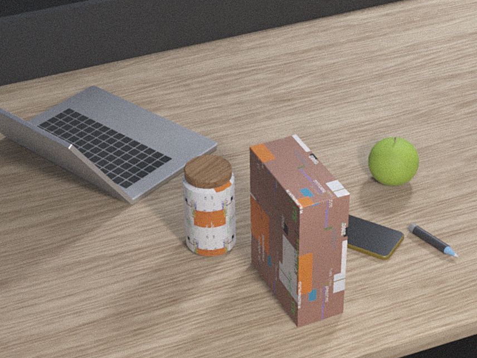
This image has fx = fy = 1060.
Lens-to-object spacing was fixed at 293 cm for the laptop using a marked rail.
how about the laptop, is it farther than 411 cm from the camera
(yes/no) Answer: no
